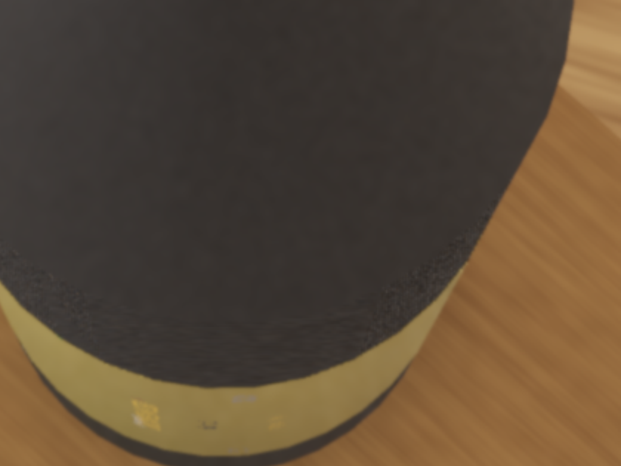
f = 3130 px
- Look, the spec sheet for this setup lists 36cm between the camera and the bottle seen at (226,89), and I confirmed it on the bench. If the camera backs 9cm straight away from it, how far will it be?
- 45cm.
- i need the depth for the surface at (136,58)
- 35.9cm.
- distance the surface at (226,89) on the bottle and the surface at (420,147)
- 3.2cm.
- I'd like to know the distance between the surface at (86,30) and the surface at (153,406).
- 16.1cm.
